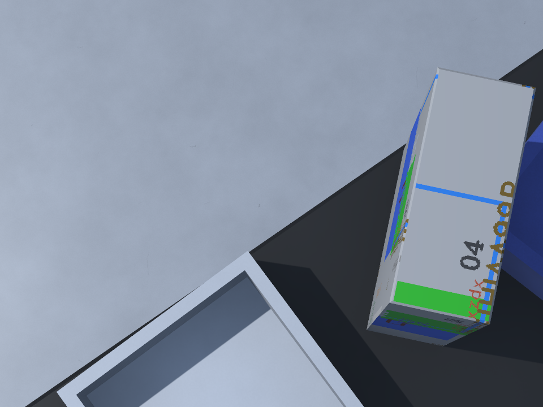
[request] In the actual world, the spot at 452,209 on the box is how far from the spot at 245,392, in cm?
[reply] Approximately 20 cm.
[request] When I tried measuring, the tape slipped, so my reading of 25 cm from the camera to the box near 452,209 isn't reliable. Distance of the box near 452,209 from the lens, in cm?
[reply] 54.2 cm, roughly.
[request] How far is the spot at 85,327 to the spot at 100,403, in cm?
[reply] approx 65.6 cm
